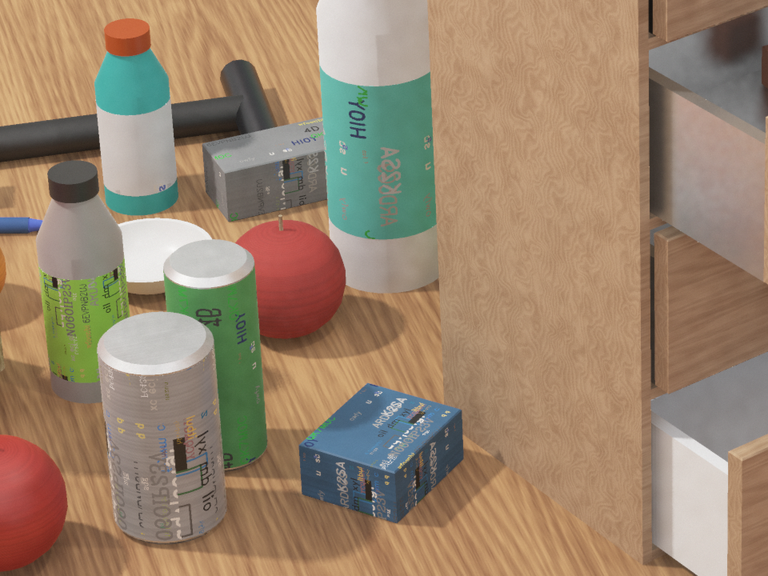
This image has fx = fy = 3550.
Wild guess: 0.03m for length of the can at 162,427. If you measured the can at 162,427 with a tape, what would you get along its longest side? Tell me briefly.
Along its longest axis, the can at 162,427 measures 0.13m.

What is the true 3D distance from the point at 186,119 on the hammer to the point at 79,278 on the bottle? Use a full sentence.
A string stretched from the point at 186,119 on the hammer to the point at 79,278 on the bottle would measure 0.34m.

